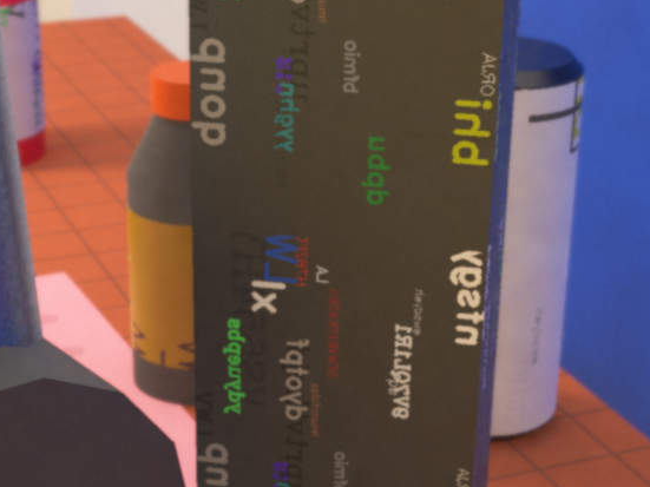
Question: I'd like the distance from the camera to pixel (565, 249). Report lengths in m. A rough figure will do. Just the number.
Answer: 0.55

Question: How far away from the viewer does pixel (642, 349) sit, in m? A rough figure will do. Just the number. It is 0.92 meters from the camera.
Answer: 0.92

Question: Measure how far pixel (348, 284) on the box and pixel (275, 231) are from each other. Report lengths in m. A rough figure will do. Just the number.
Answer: 0.02

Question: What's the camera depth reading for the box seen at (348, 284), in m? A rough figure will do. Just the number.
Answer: 0.36

